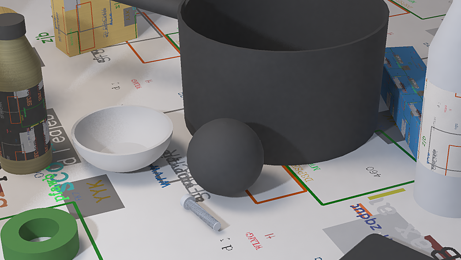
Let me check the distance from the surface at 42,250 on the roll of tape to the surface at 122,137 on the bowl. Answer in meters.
0.2 m.
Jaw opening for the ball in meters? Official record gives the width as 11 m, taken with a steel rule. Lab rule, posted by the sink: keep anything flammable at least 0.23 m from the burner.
That 11 m doesn't fit this picture. I'd estimate 0.06 m.
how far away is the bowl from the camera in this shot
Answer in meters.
0.85 m.
